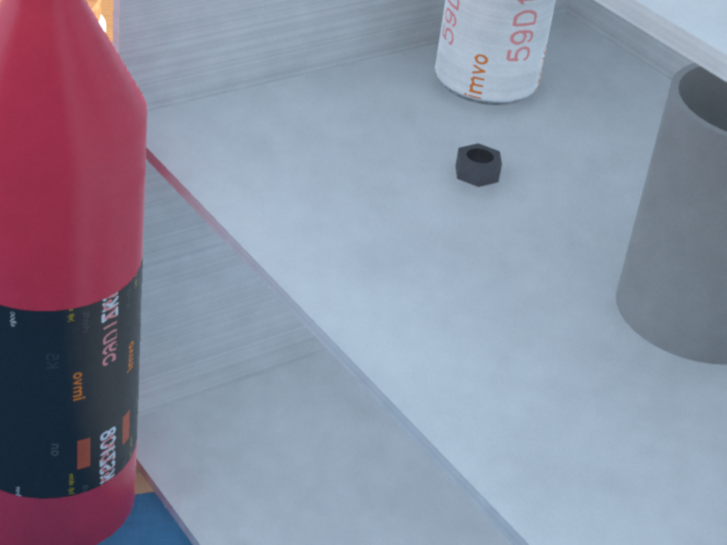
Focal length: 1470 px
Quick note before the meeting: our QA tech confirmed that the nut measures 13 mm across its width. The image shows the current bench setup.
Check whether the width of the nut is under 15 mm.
yes
